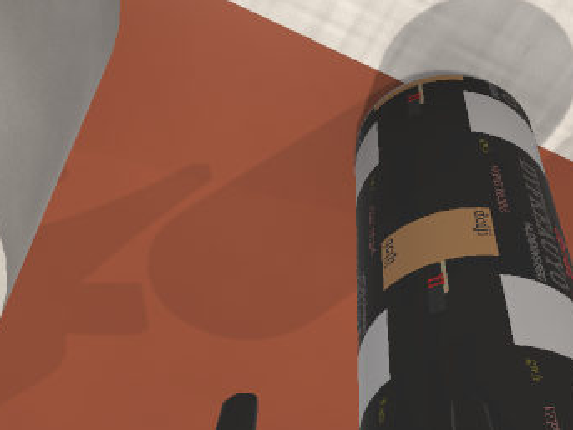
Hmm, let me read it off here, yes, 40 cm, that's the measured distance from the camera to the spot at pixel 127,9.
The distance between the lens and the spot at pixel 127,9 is 40 cm.
